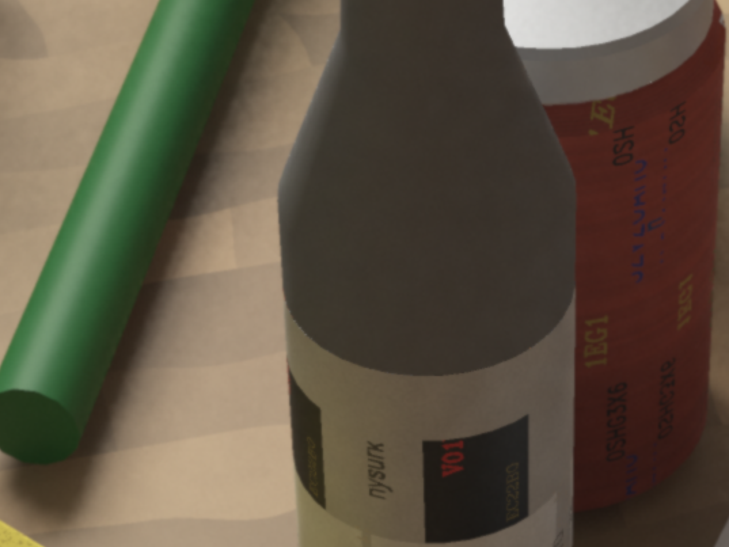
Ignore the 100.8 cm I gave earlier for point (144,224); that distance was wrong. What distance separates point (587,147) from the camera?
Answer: 70.6 cm
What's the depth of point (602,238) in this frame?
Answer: 72.4 cm
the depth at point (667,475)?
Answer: 78.4 cm
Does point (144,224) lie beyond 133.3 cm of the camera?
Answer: no
